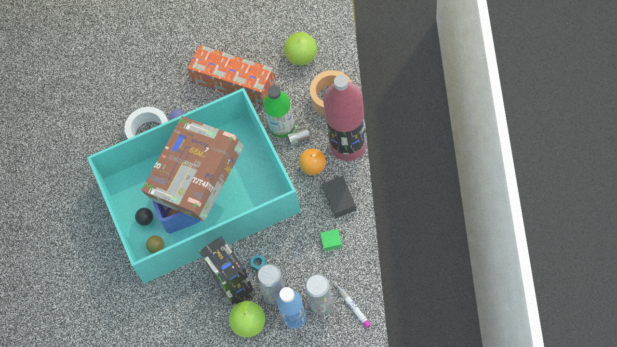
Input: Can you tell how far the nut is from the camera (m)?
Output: Approximately 2.5 m.
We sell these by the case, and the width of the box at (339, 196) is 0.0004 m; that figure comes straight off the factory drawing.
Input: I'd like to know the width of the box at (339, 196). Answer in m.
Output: That 0.0004 m doesn't fit this picture. I'd estimate 0.05 m.
